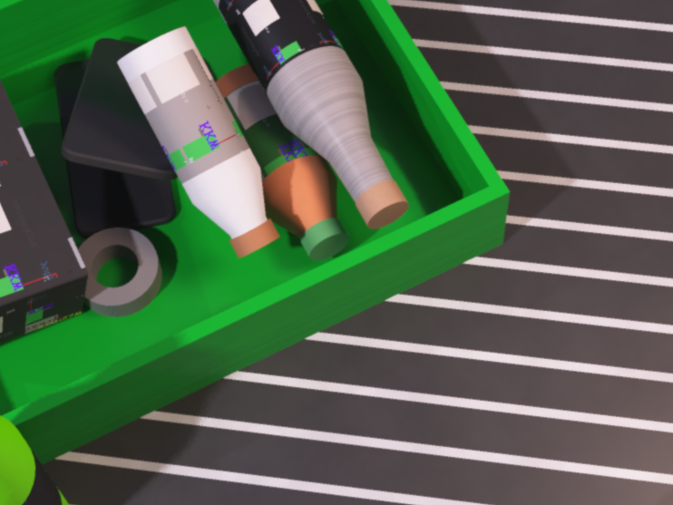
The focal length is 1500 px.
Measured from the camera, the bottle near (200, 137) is 934 millimetres away.
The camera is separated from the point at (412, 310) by 1006 millimetres.
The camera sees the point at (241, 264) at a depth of 1023 millimetres.
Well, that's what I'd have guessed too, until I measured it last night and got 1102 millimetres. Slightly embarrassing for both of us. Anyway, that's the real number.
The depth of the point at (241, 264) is 1102 millimetres.
